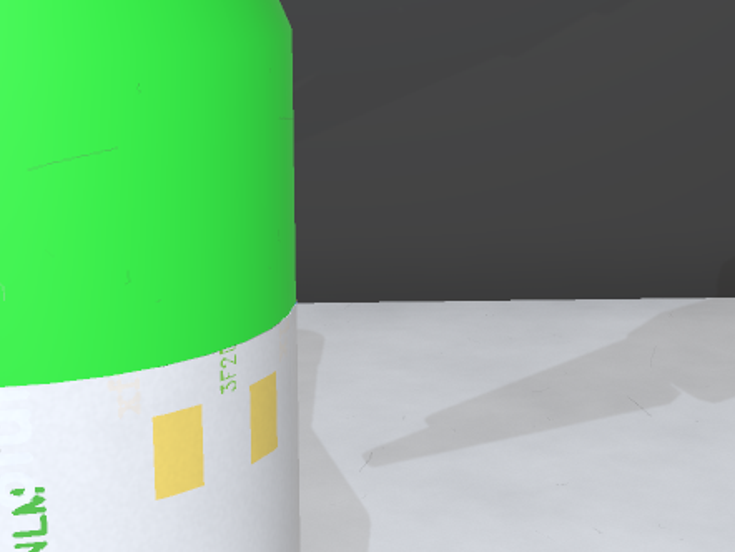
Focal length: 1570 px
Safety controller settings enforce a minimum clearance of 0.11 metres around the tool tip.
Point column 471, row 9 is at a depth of 0.764 metres.
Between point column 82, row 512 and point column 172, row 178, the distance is 0.04 metres.
